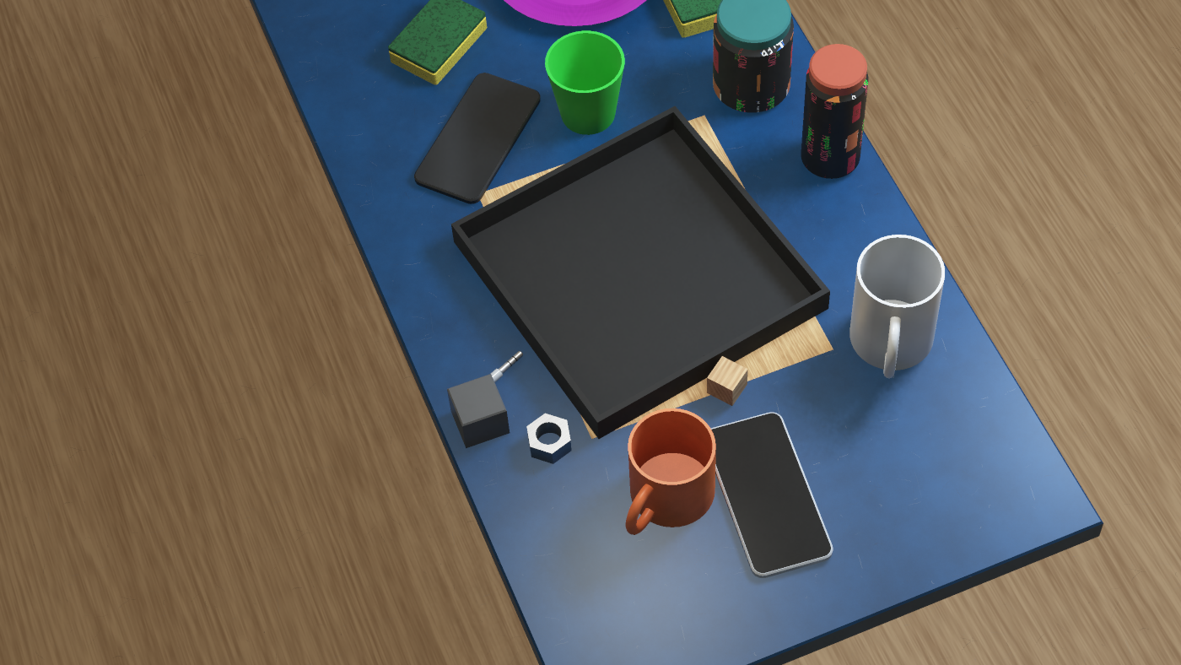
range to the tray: 220 cm
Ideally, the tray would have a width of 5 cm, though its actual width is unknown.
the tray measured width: 27 cm
